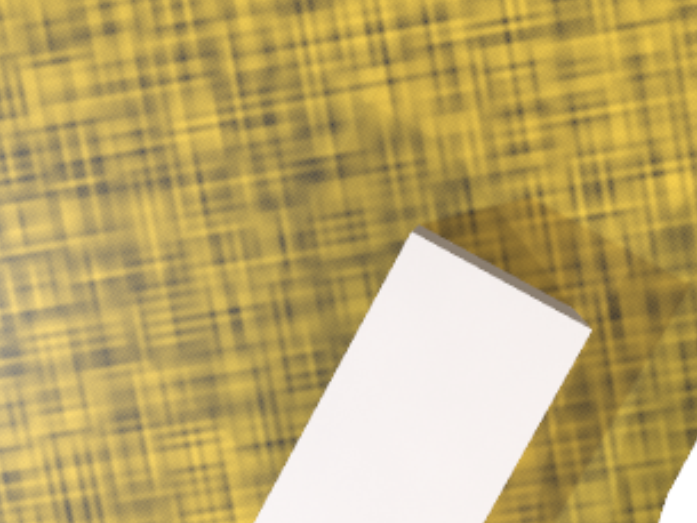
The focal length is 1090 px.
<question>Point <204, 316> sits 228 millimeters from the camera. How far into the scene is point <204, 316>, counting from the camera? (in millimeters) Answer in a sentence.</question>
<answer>You said it's 228 millimeters.</answer>
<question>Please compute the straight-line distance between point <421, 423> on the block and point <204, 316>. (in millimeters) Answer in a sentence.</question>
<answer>I get 57 millimeters.</answer>
